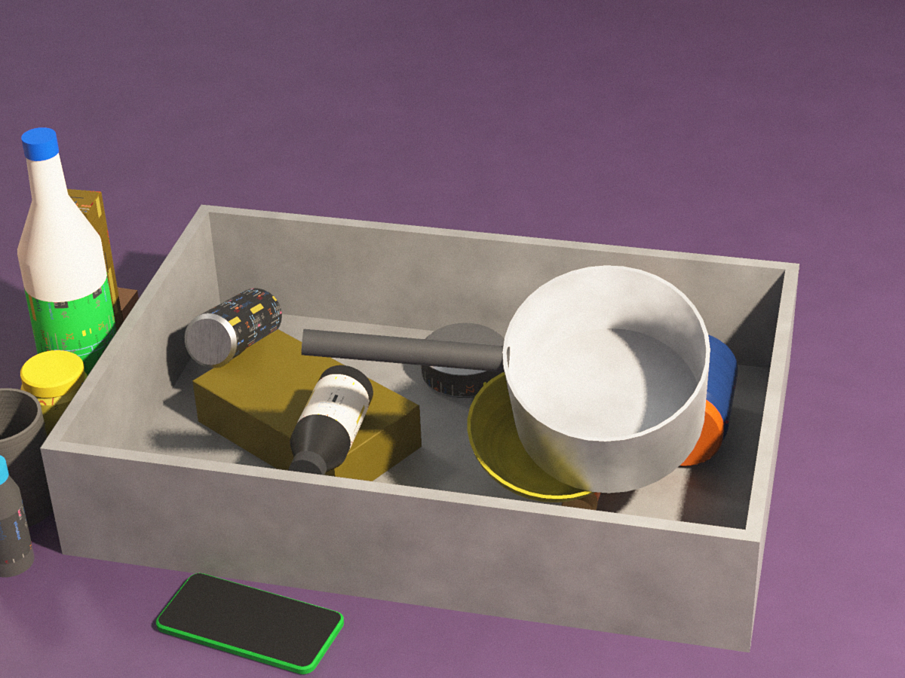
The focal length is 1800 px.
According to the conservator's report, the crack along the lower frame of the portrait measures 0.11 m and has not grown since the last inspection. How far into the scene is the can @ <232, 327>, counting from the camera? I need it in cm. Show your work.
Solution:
True size ≈ 4.9 cm
Edge pixels: (219, 304), (246, 348)
Apparent size = √((246 - 219)² + (348 - 304)²) = 52 px
Depth = focal length · true size / apparent size = 1800 · 4.9 / 52 = 169.6 cm
